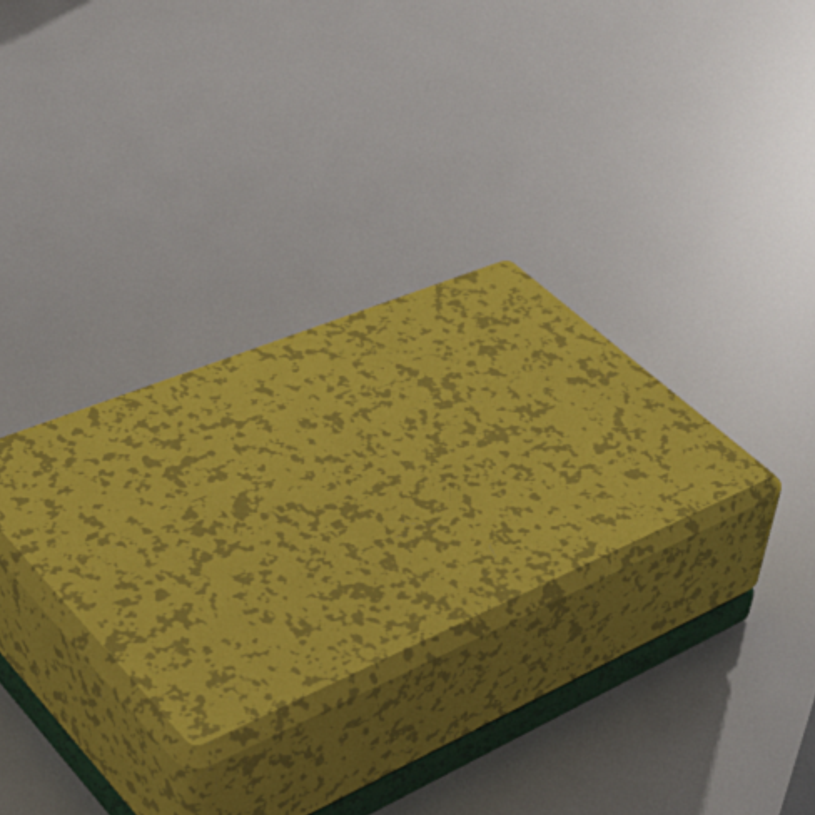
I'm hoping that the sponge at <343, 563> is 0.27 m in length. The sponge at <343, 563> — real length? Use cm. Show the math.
Distance: about 30.4 cm
Opposite edges: (20, 707), (655, 378)
Size in the image = sqrt((655 - 20)^2 + (707 - 378)^2) = 715 px
Focal length: about 2070 px
Real size = distance * size in the image / focal length = 30.4 * 715 / 2070 = 10.5 cm
